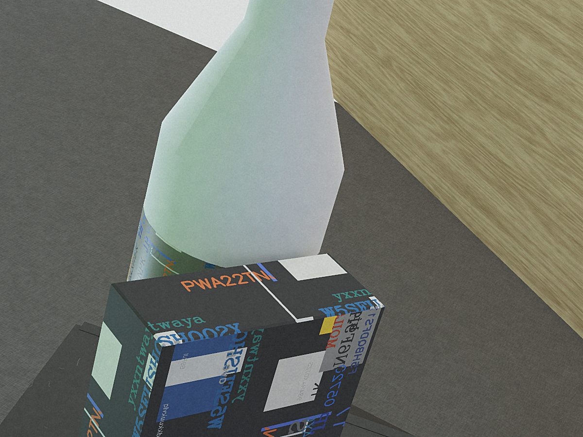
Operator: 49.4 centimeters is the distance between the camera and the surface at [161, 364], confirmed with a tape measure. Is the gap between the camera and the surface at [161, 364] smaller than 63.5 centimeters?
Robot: Yes
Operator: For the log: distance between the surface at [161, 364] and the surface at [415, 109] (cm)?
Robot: I get 541.9 centimeters.
